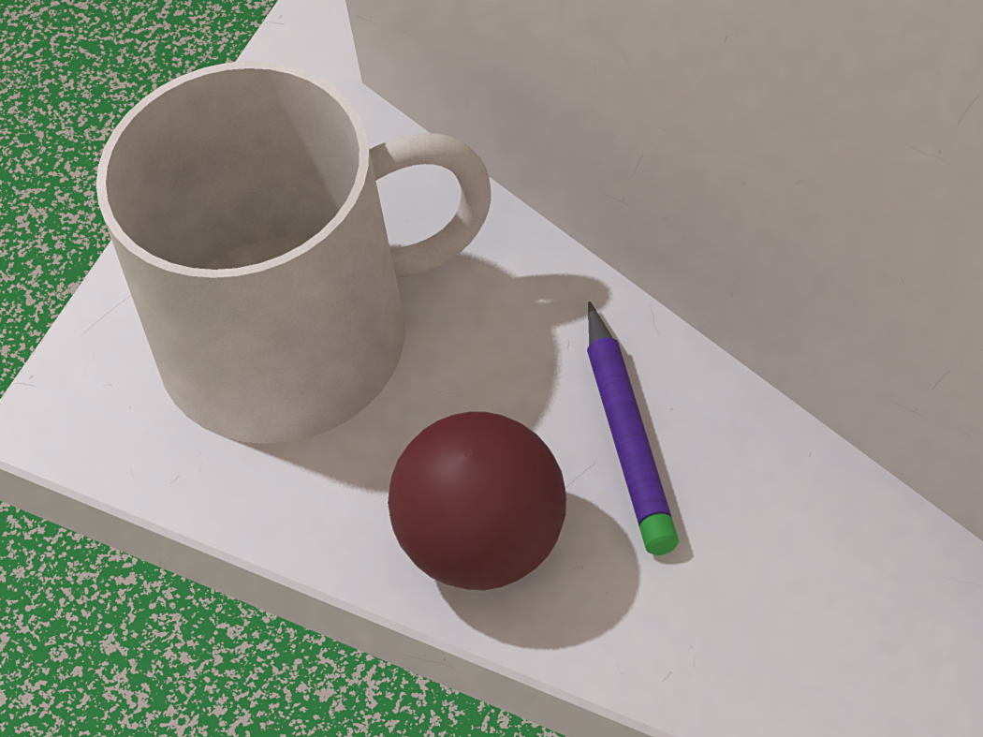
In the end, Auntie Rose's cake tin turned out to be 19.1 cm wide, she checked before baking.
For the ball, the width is 5.4 cm.
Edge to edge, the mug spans 12.1 cm.
